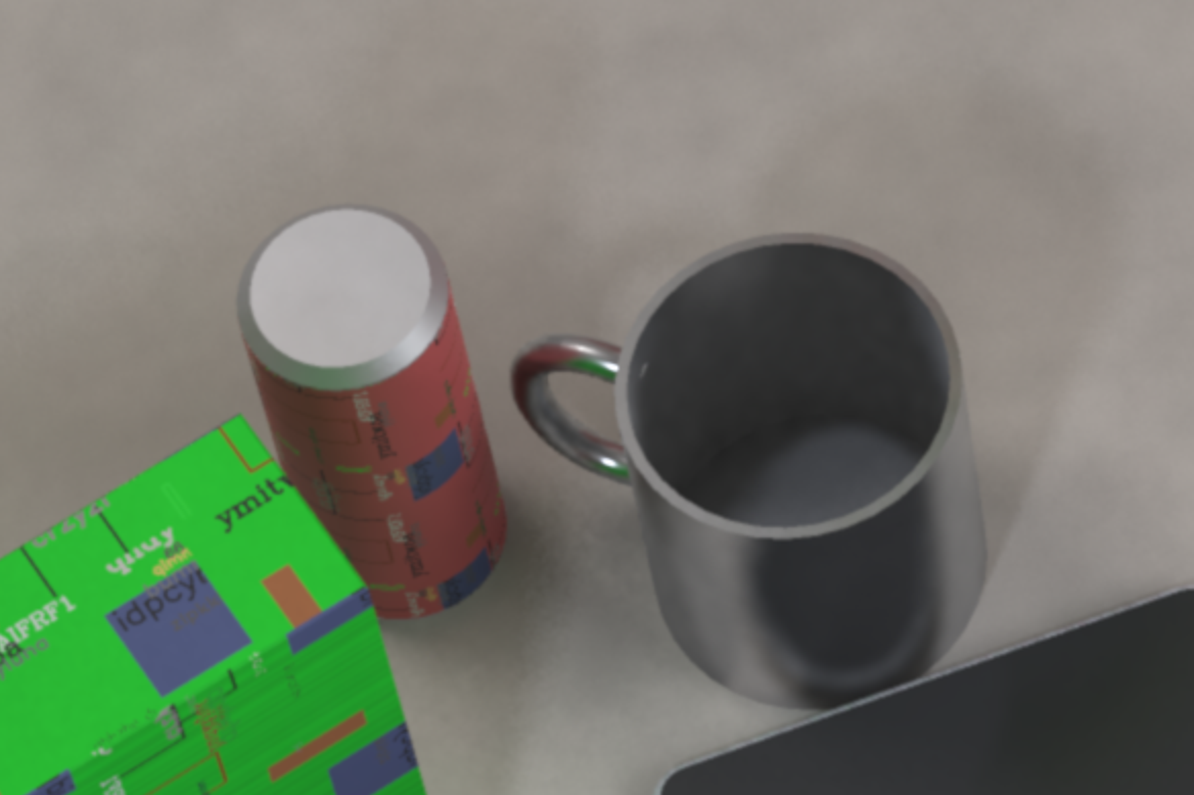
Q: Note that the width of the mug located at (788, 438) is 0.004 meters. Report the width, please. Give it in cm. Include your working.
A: 0.004 meters can't be right, so I'll go by the picture.
Depth ≈ 208.8 cm
Opposite edges: (647, 547), (964, 390)
Span in pixels = √((964 - 647)² + (547 - 390)²) = 354 px
Focal length ≈ 8200 px
Physical span = depth × span in pixels / focal length = 208.8 × 354 / 8200 = 9.0 cm
